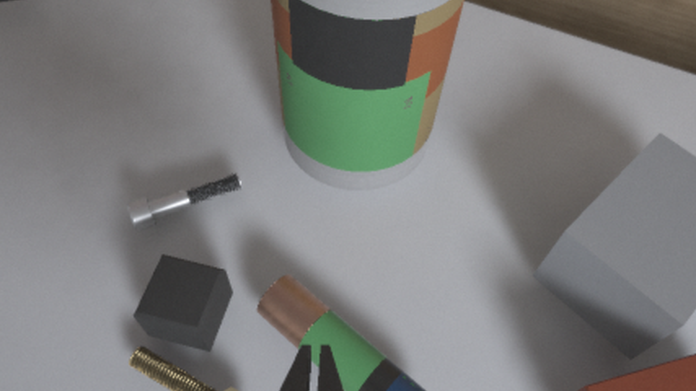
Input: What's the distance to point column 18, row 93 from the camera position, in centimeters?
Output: about 27.8 centimetres
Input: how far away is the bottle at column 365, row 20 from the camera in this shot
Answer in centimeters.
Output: about 17.4 centimetres
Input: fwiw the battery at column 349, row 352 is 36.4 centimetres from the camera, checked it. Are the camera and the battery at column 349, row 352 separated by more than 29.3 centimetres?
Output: yes
